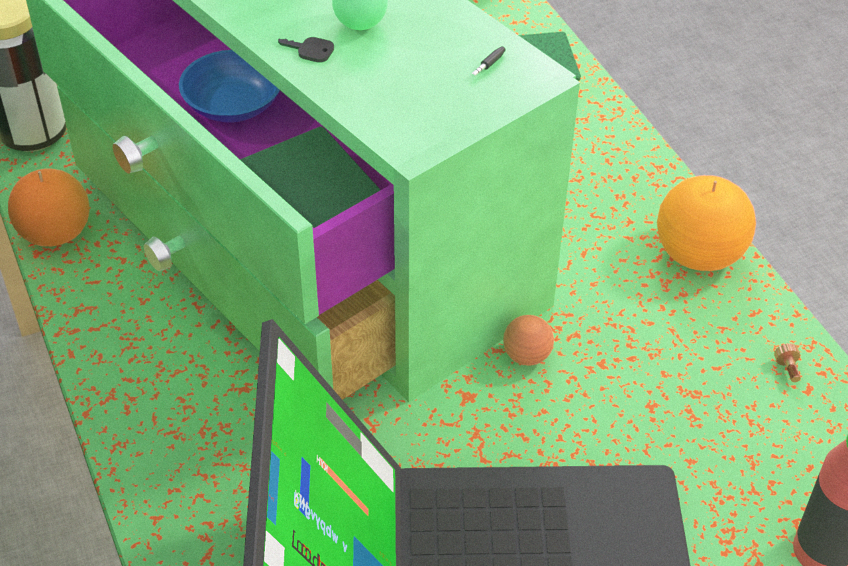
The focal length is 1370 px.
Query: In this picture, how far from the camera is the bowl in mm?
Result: About 1109 mm
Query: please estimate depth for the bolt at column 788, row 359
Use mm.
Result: About 1077 mm
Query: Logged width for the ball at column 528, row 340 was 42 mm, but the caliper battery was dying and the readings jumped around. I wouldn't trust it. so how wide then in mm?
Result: About 38 mm
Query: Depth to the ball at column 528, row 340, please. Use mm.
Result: About 1059 mm
